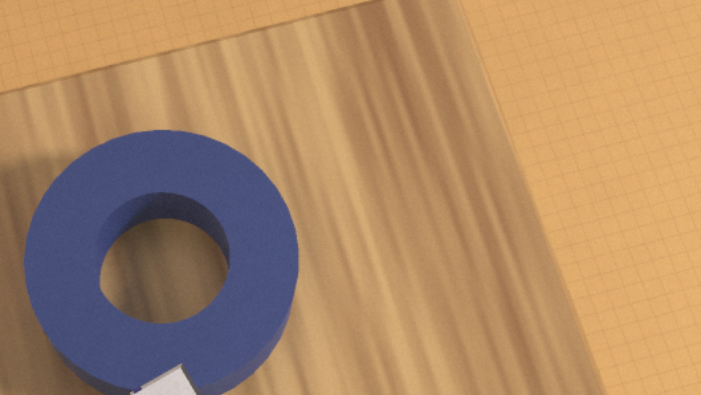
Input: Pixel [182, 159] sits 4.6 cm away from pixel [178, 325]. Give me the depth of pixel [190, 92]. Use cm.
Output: 36.9 cm
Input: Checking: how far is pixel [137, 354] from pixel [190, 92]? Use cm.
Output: 8.7 cm
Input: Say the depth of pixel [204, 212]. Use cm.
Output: 33.9 cm
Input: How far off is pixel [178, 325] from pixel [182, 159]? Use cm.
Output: 4.6 cm
